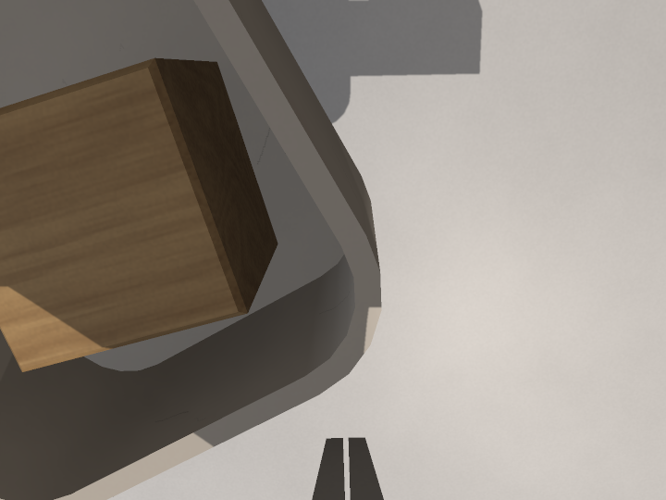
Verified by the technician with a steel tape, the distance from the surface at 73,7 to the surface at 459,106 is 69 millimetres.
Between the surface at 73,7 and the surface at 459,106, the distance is 69 millimetres.
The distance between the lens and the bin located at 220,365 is 96 millimetres.
